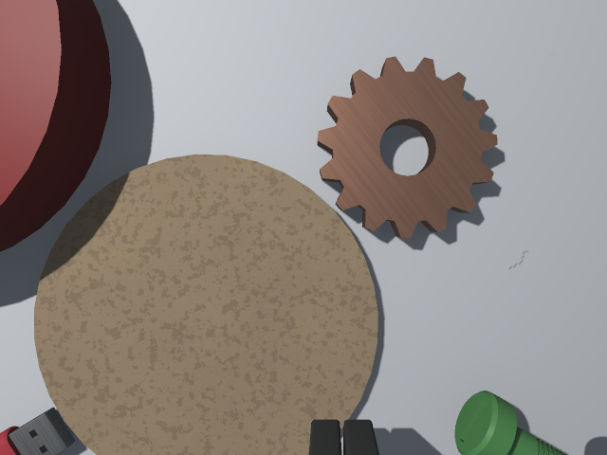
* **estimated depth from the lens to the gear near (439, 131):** 115 millimeters
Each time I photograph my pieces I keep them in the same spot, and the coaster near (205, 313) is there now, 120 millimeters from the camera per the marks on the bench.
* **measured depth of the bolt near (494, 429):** 104 millimeters
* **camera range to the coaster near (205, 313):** 120 millimeters
